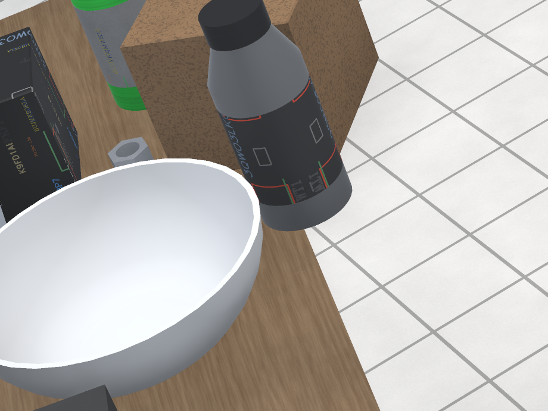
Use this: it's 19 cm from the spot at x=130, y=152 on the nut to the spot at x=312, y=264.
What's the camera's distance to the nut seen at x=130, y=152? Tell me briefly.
133.3 cm from the camera.
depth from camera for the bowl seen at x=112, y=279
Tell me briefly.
Depth: 121.9 cm.
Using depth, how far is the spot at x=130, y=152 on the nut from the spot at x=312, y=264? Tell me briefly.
The answer is 19 cm.
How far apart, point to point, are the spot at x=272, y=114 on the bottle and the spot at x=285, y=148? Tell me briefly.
Straight line: 2.2 cm.
